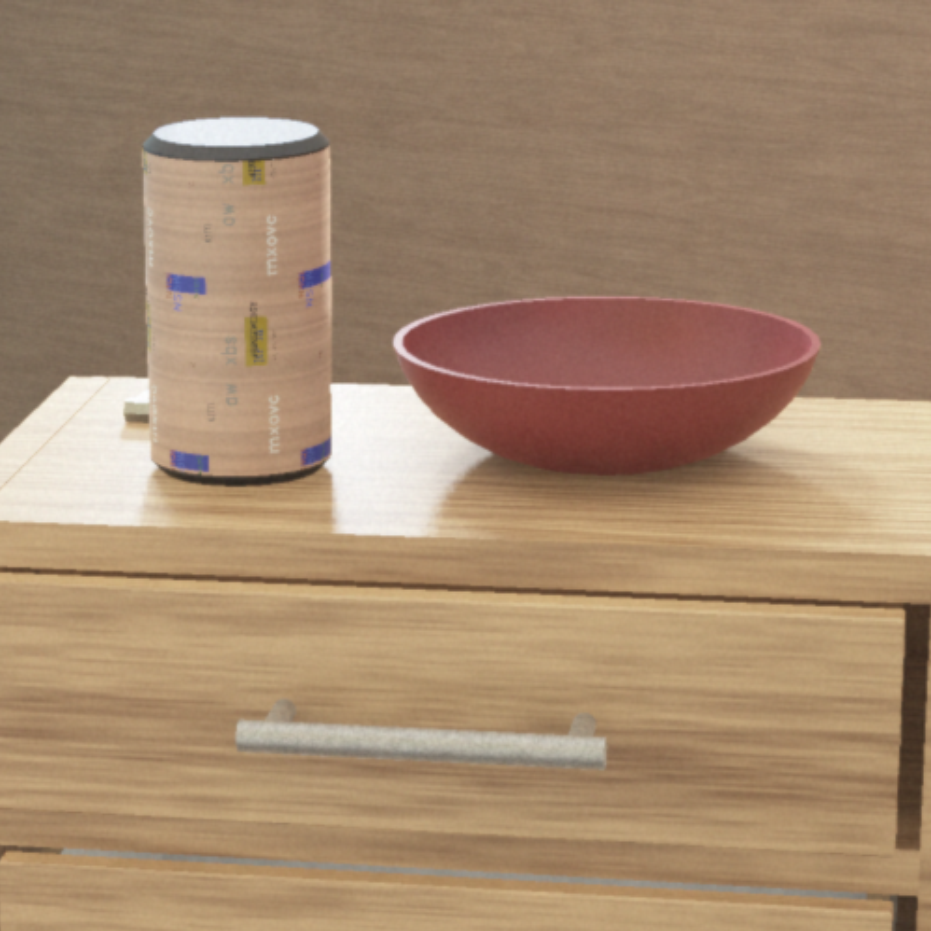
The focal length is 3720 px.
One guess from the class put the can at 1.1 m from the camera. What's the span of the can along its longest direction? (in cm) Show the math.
Distance ≈ 132.1 cm
Edges: (236, 118), (239, 485)
Apparent span = sqrt((239 - 236)^2 + (485 - 118)^2) = 367 px
Physical span = distance * apparent span / focal length = 132.1 * 367 / 3720 = 13.0 cm
